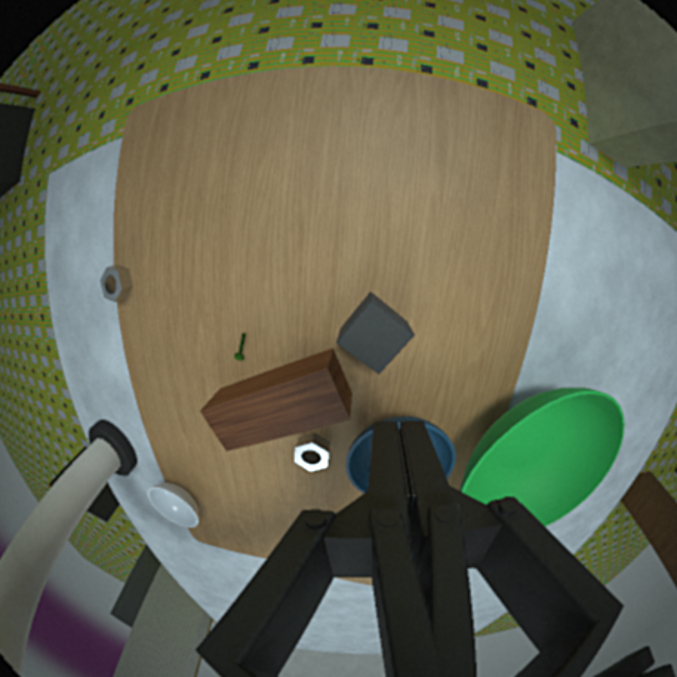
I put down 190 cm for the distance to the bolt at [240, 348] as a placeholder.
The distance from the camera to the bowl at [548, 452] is 25 cm.
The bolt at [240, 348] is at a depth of 23.9 cm.
